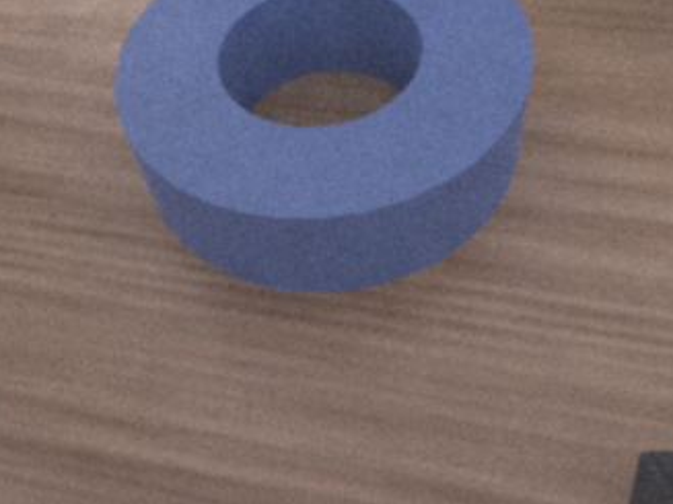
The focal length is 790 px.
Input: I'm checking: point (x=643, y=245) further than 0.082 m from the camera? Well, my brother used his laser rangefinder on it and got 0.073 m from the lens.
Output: nope
